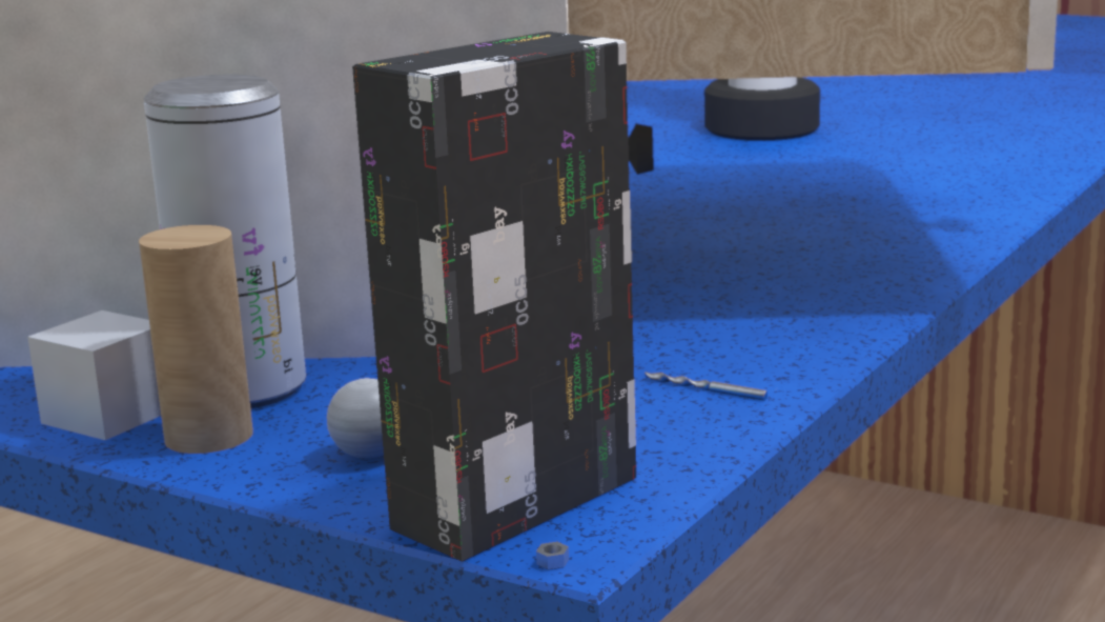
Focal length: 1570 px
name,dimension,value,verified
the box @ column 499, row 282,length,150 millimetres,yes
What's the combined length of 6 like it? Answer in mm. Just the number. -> 900
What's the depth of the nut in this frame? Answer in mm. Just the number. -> 467
